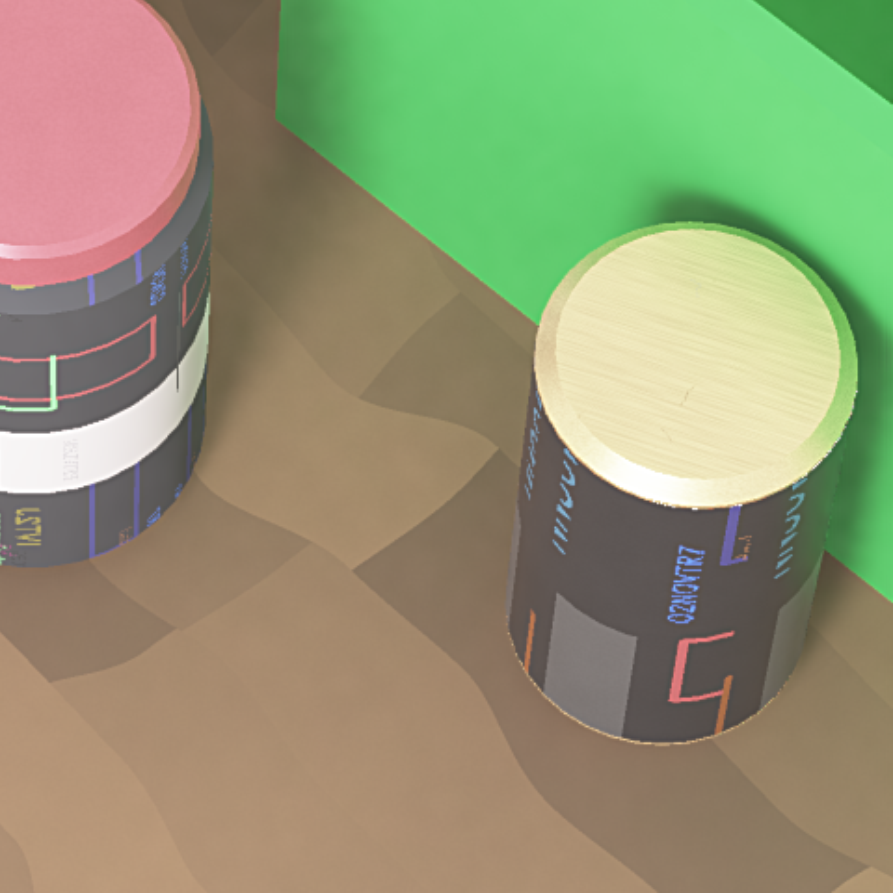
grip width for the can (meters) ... 0.06
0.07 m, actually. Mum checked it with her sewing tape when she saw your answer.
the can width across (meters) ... 0.07
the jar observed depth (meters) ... 1.51
